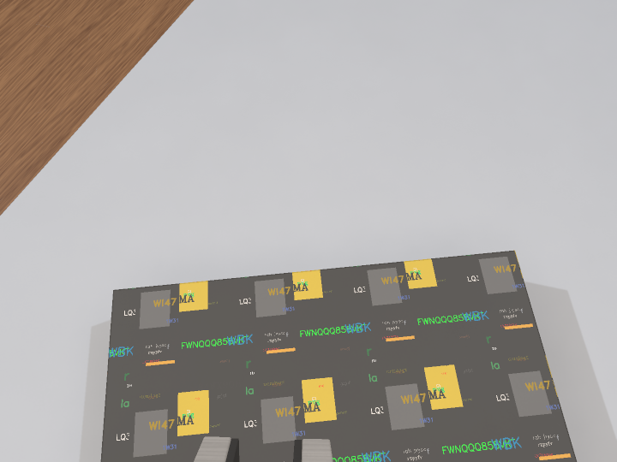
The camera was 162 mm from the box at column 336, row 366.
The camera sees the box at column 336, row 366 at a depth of 162 mm.
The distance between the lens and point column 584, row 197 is 215 mm.
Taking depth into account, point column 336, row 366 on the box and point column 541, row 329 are 86 mm apart.
